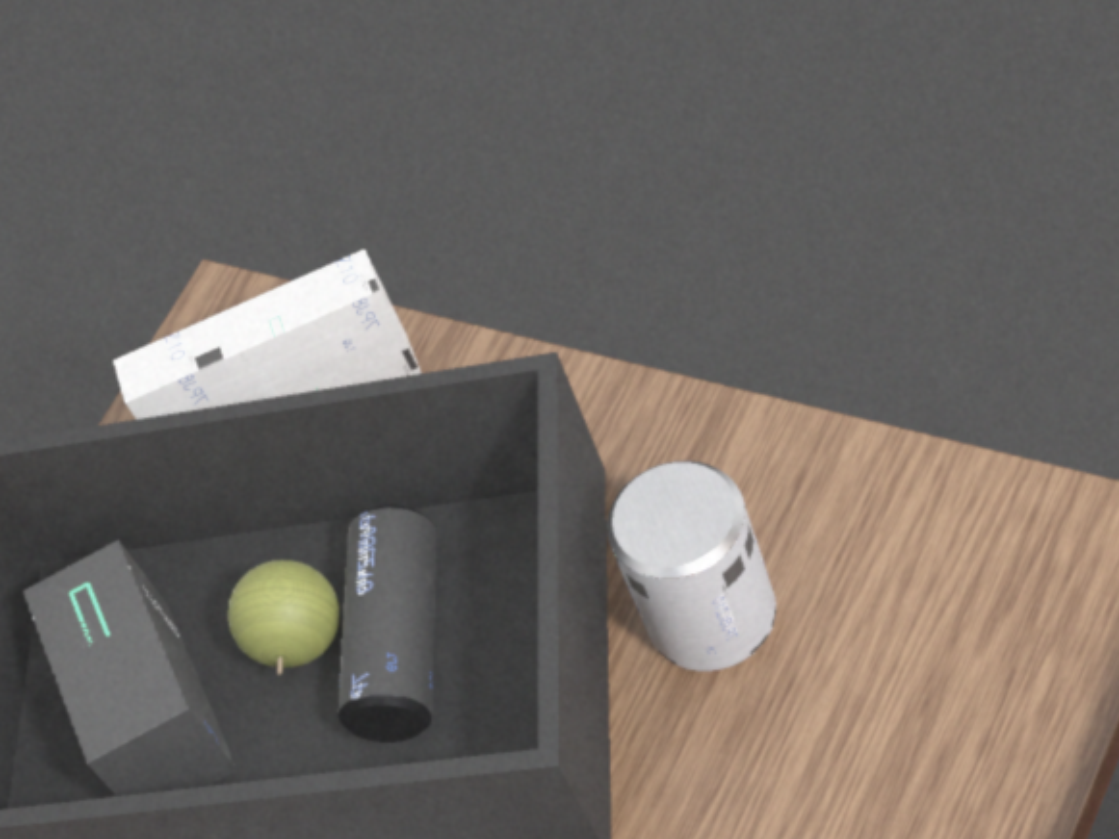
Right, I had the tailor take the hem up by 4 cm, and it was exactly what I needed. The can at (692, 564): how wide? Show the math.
Depth ≈ 121.2 cm
Opposite edges: (628, 587), (756, 544)
Span in pixels = √((756 − 628)² + (587 − 544)²) = 135 px
Focal length ≈ 2280 px
True span = depth × span in pixels / focal length = 121.2 × 135 / 2280 = 7.2 cm
